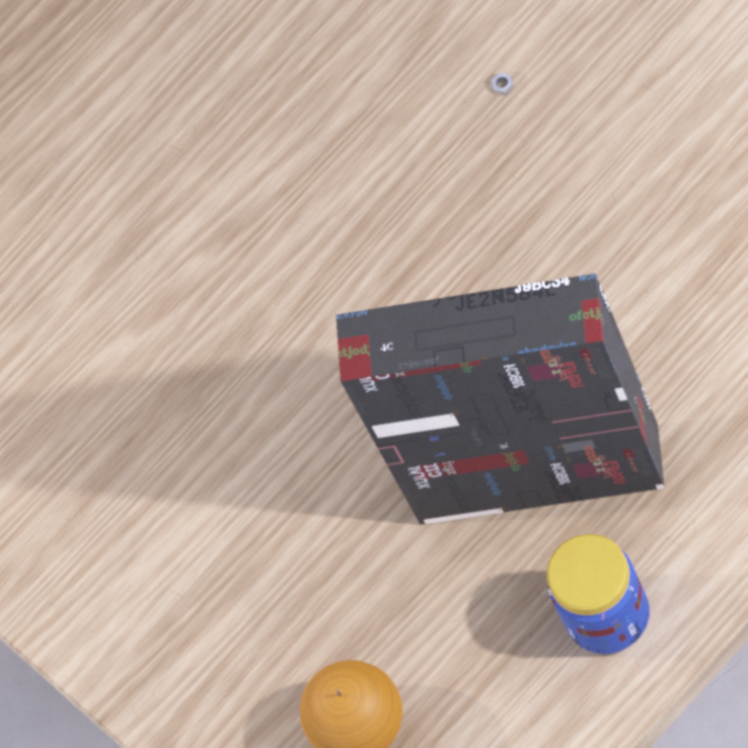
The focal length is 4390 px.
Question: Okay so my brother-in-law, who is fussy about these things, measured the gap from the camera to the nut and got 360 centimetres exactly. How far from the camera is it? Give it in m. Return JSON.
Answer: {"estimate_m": 3.6}

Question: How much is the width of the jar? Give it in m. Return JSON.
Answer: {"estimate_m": 0.06}

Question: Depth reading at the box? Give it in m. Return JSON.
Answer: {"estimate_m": 3.25}

